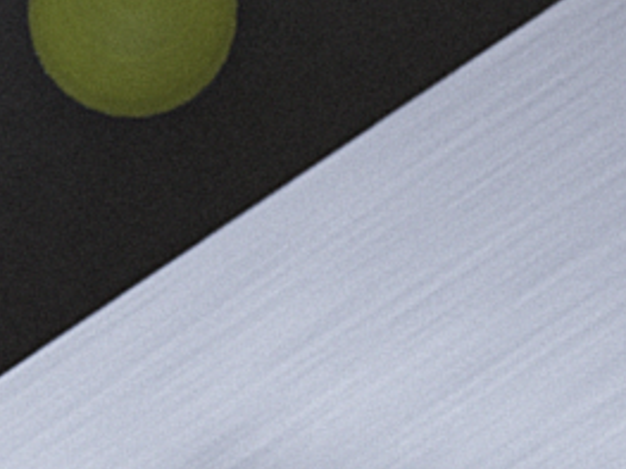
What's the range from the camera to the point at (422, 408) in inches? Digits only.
23.1

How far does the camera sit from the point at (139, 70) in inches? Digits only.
37.3

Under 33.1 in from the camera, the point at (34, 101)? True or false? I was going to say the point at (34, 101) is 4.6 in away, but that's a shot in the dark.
False

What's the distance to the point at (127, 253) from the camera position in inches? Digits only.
39.7

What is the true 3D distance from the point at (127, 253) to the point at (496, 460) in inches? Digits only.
17.3

